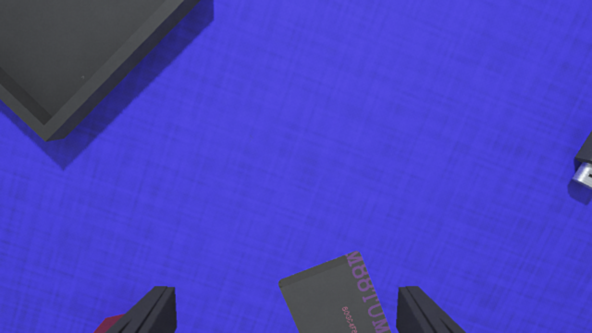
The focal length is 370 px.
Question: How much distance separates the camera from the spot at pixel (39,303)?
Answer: The distance from the camera to the spot at pixel (39,303) is 0.225 m.

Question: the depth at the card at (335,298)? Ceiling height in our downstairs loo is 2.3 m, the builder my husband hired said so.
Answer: The distance between the lens and the card at (335,298) is 0.228 m.

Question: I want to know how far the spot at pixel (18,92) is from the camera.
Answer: Along the camera's viewing axis, the spot at pixel (18,92) is 0.194 m out.

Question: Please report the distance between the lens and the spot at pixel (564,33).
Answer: The distance from the camera to the spot at pixel (564,33) is 0.204 m.

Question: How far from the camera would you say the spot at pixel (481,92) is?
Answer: The depth of the spot at pixel (481,92) is 0.209 m.

